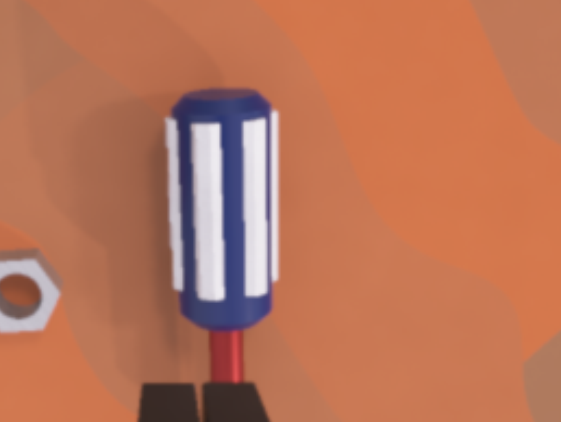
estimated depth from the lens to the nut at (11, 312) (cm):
24.8
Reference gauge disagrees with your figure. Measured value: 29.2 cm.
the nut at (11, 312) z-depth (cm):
29.2
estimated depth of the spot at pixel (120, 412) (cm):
31.3
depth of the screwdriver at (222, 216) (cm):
27
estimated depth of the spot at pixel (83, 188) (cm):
29.2
